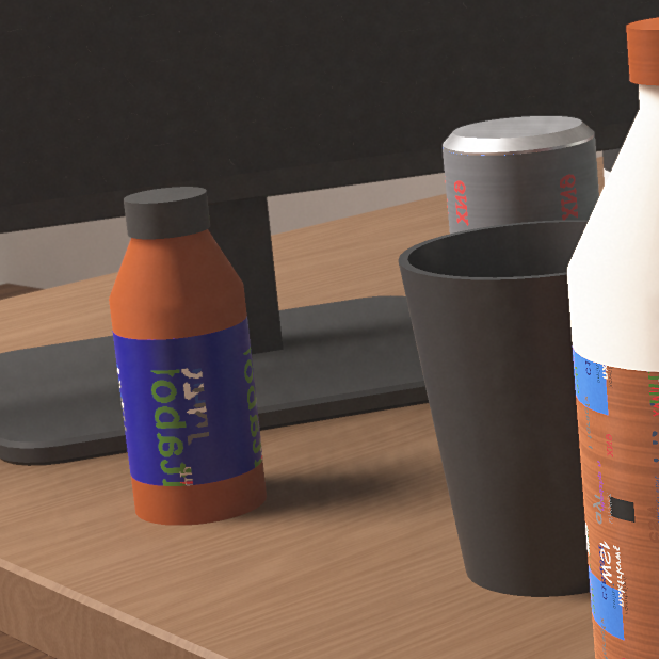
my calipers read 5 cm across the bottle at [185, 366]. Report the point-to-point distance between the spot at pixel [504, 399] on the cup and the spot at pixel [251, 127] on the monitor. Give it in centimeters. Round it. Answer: Straight line: 33 cm.
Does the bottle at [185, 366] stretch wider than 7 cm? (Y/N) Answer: N.
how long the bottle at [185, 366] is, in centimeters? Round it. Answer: 13 cm end to end.
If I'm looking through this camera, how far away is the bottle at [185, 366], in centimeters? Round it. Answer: That's 80 cm.
